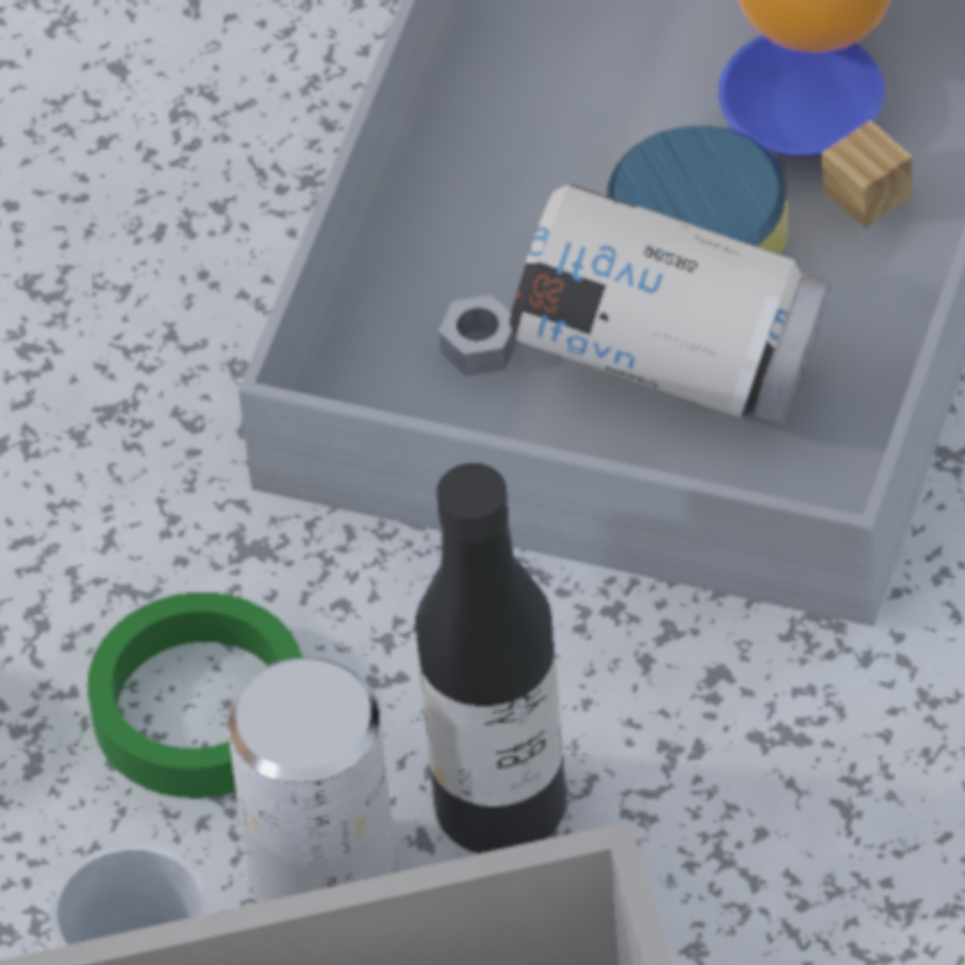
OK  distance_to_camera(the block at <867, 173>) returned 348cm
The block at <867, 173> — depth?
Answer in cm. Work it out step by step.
Depth = 348.0 cm, as given
No estimate is needed, so the answer is 348.0 cm.
